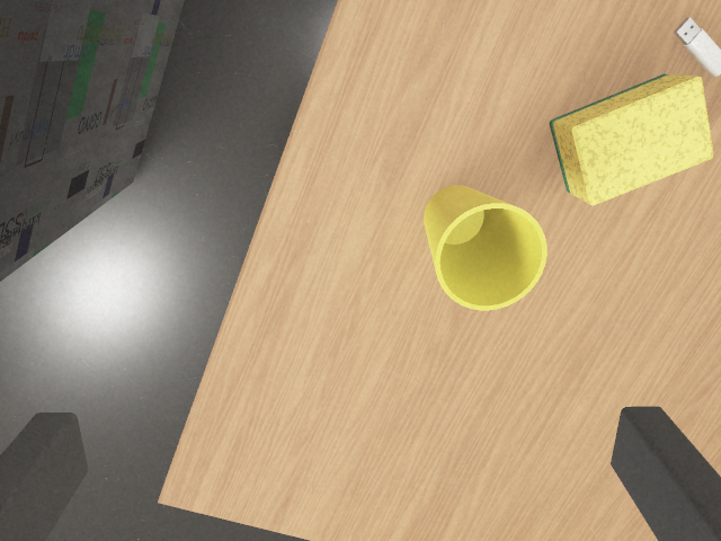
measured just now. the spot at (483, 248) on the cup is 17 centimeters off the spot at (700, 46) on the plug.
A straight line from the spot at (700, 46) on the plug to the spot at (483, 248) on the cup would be 17 centimeters long.
